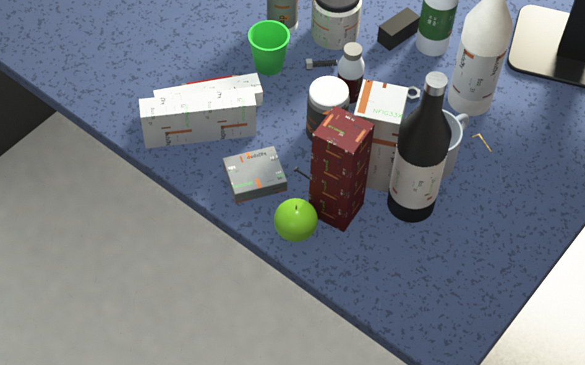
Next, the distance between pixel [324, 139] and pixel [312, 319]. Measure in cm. 97 cm
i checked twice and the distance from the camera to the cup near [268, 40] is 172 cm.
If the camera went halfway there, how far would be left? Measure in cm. 86 cm
